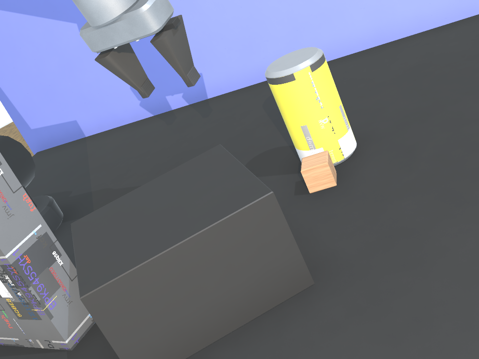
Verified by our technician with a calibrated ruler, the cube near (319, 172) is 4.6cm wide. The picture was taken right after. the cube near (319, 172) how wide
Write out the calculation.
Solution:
Real size ≈ 4.6 cm (as stated)
There's nothing to calculate: the width is 4.6 cm.
